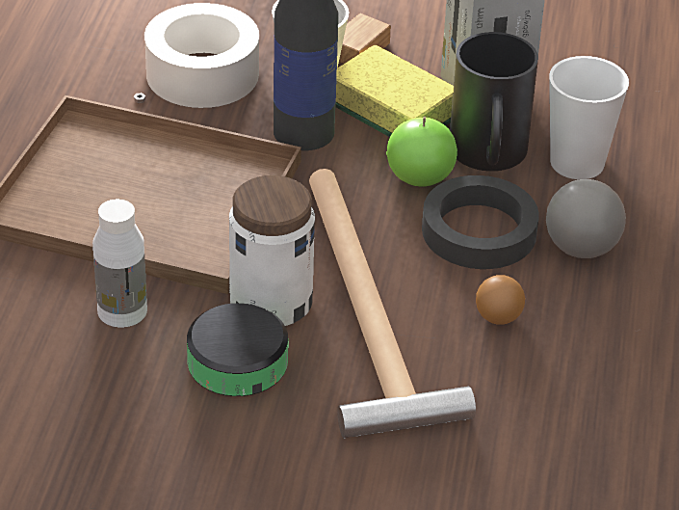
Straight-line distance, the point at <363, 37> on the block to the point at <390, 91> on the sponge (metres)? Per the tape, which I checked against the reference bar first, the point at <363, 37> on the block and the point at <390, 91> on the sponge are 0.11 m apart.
It comes to 0.11 m.
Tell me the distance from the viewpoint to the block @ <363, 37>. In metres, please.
It's 1.92 m away.
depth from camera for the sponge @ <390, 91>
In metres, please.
The depth is 1.84 m.
